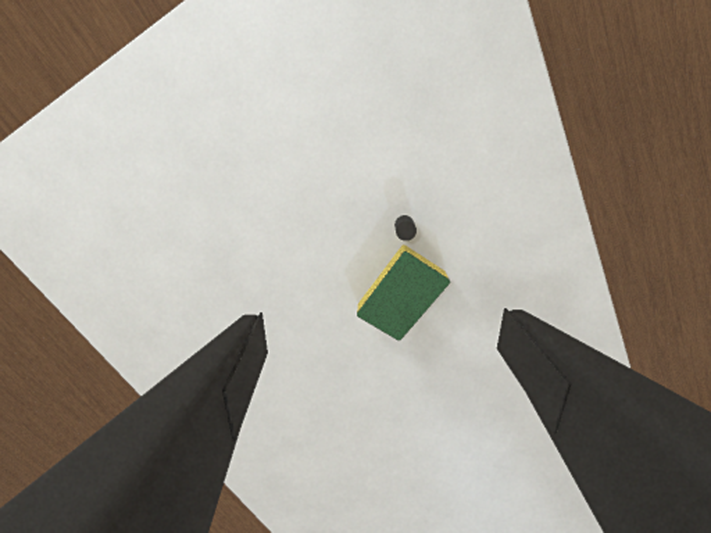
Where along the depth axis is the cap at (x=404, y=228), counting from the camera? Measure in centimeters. roughly 31cm
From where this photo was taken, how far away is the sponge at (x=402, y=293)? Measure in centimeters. roughly 34cm
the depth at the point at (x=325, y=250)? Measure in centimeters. roughly 35cm
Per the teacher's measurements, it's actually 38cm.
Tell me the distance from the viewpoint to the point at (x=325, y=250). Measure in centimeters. 38cm
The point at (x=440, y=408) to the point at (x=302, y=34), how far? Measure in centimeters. roughly 47cm
